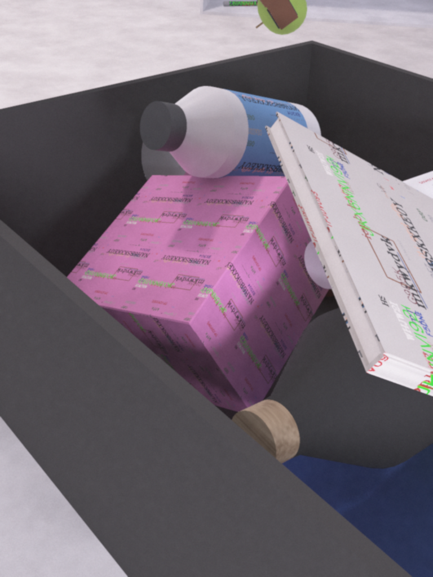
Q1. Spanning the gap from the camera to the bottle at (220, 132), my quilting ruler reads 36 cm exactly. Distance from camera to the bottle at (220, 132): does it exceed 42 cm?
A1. Nope

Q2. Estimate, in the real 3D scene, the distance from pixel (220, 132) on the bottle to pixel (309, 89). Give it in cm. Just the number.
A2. 22.4

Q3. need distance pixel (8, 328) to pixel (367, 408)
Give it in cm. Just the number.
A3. 16.4

